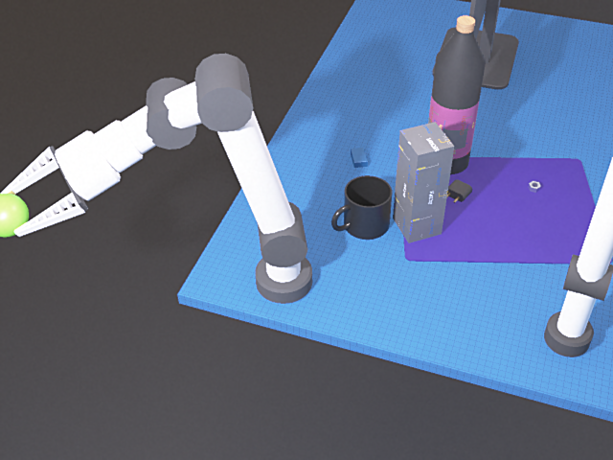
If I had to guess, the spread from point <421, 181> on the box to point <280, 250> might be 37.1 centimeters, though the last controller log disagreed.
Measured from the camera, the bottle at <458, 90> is 143.6 centimeters away.
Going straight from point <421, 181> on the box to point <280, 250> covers 27 centimeters.
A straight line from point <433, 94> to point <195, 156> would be 154.5 centimeters long.
